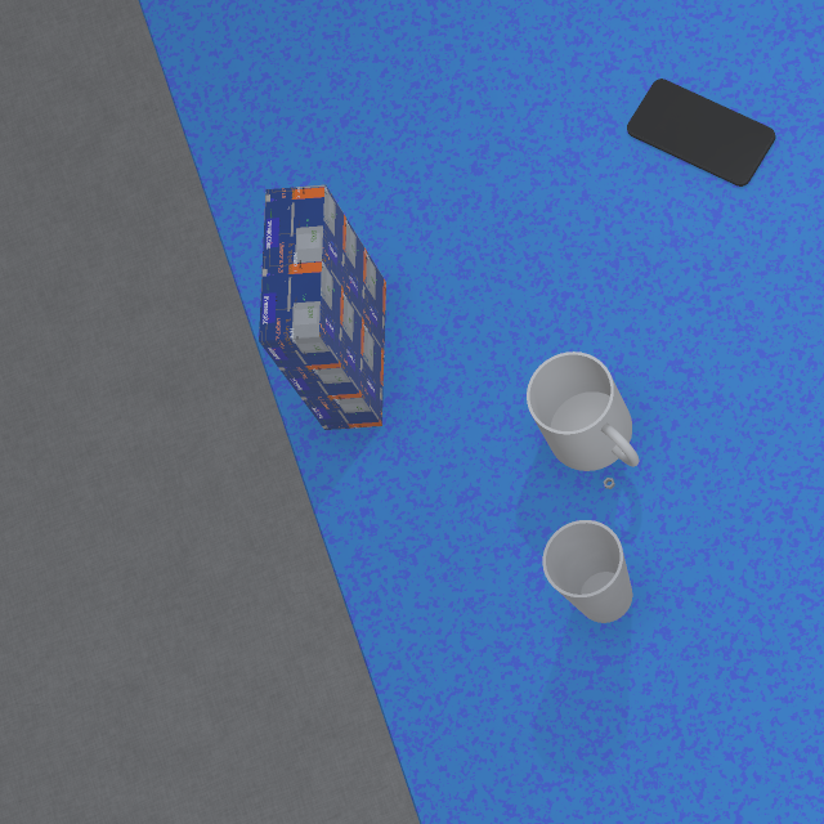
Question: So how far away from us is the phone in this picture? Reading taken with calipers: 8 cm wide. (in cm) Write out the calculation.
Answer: Real size ≈ 8.0 cm (as stated)
Endpoints: (687, 161), (715, 101)
Apparent size = sqrt((715 - 687)^2 + (161 - 101)^2) = 66 px
Focal length ≈ 3190 px
Depth = focal length * real size / apparent size = 3190 * 8.0 / 66 = 386.7 cm
